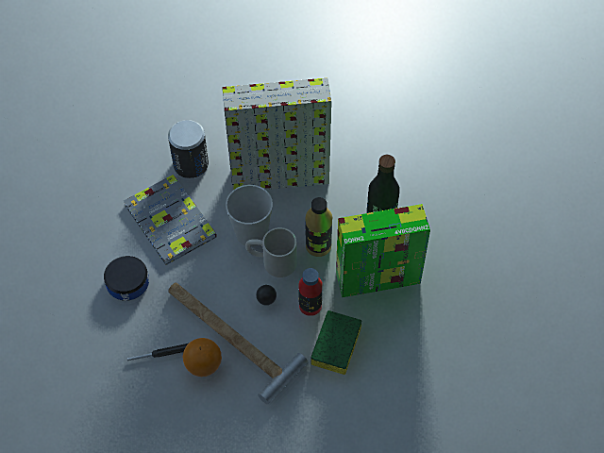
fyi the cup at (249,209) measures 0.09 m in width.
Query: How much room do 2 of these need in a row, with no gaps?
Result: That would be 0.18 m.
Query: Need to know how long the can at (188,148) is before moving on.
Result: It's 0.12 m long.
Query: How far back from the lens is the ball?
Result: Depth: 2.03 m.
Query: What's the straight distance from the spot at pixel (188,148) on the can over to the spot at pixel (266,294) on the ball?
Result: 0.34 m
